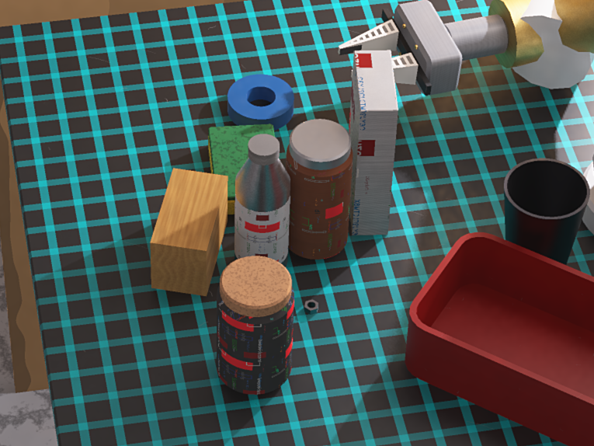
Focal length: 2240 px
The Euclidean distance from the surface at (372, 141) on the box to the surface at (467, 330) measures 0.21m.
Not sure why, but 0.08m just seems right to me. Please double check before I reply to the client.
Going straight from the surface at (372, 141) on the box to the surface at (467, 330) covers 0.21m.
